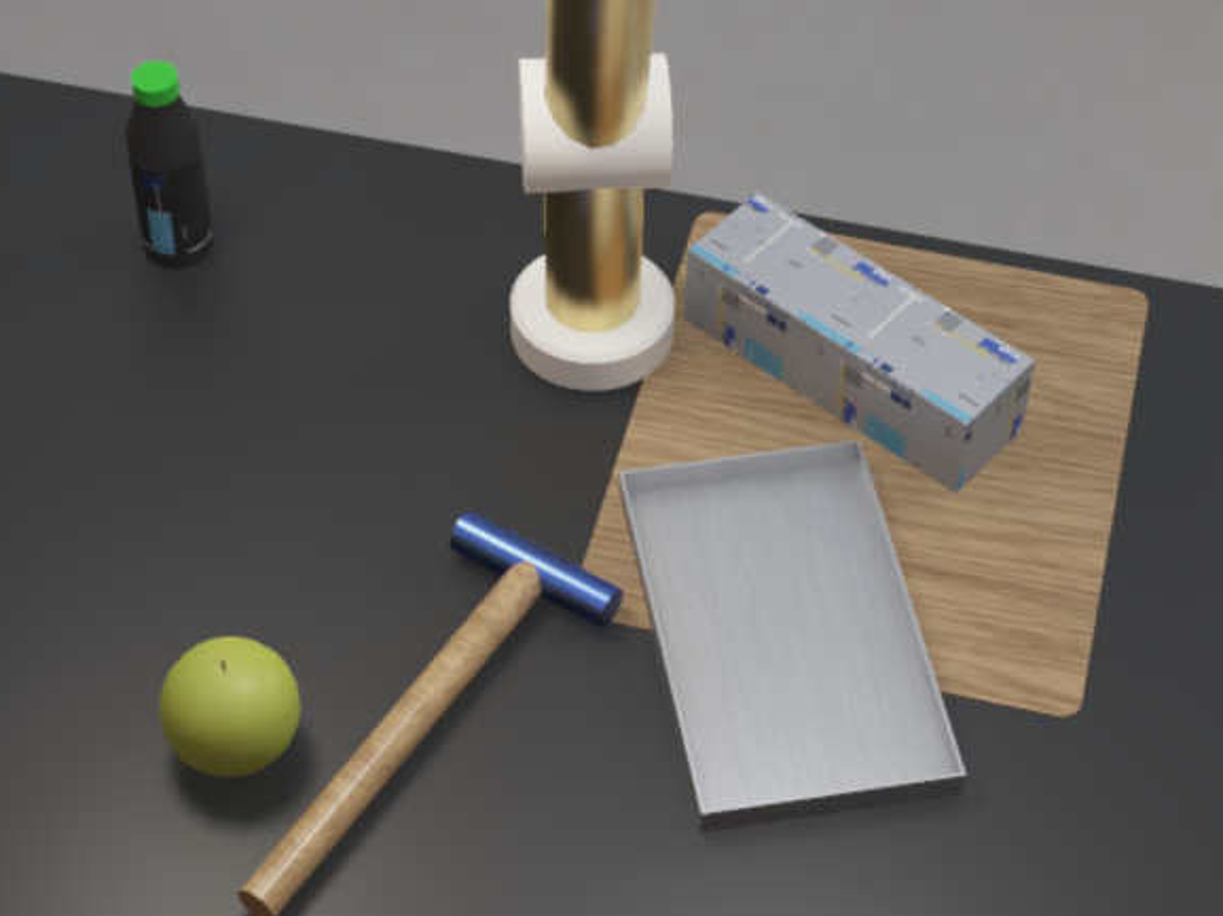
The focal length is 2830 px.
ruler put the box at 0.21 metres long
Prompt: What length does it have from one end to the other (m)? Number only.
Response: 0.21

